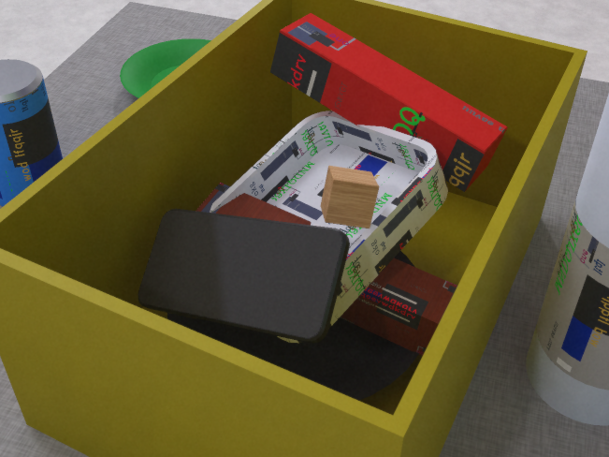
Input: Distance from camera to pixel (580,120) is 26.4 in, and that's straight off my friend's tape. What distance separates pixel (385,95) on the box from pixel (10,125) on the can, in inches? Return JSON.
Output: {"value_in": 10}
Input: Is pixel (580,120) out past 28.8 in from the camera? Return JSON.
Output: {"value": false}
